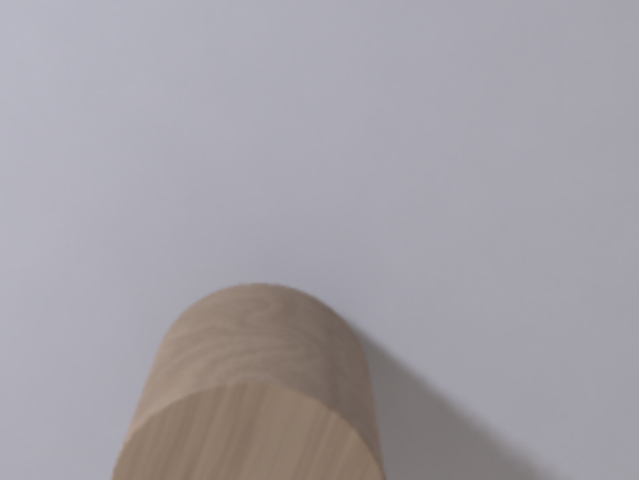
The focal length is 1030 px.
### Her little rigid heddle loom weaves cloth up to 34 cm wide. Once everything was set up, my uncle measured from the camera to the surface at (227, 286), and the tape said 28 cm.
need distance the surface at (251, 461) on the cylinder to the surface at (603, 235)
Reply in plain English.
11.8 cm

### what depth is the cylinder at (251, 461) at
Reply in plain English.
The camera is 21.6 cm from the cylinder at (251, 461).

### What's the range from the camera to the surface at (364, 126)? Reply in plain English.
27 cm.

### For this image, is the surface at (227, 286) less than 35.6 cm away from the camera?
Yes

